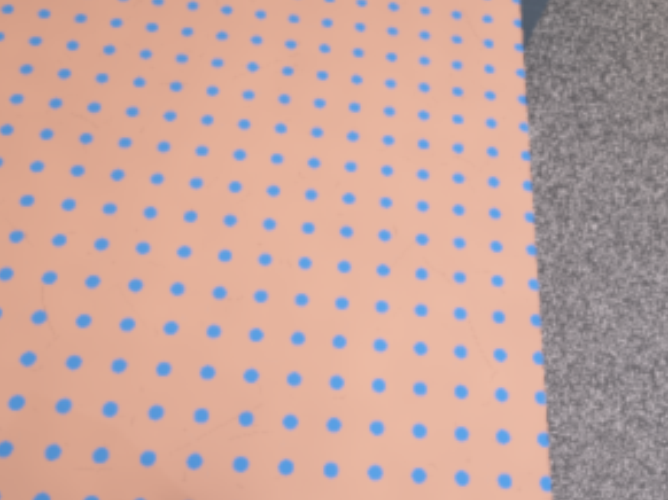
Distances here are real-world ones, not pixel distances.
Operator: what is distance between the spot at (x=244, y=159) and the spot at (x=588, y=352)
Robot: approx. 988 millimeters
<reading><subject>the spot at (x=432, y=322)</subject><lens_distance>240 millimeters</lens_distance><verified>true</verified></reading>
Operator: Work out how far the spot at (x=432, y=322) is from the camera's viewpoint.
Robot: 240 millimeters
